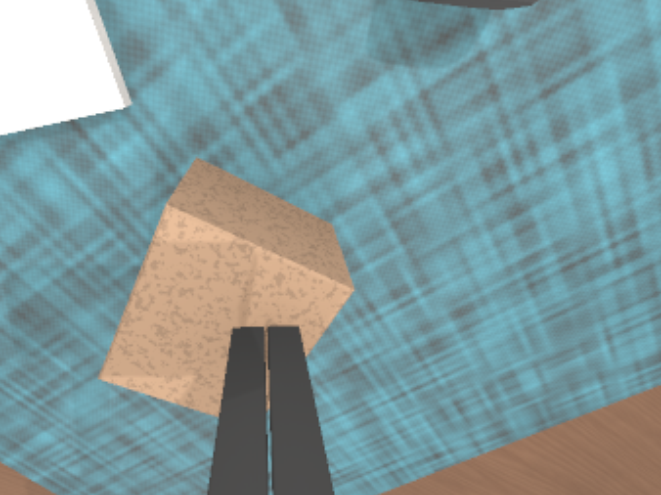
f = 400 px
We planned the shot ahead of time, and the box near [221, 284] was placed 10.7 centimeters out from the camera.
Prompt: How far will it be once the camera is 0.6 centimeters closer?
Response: 10.1 centimeters

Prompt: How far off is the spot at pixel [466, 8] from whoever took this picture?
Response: 13.4 centimeters

